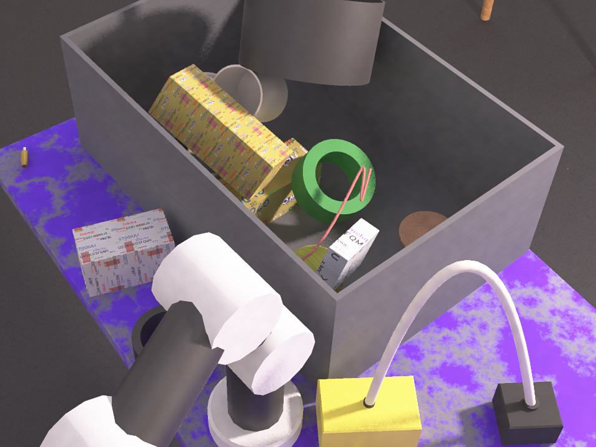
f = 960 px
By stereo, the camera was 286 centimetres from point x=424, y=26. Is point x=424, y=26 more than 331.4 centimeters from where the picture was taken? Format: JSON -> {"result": false}
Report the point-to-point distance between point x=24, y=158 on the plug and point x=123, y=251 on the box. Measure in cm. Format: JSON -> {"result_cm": 30.7}
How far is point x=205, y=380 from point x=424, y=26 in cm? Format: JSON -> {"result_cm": 211.5}
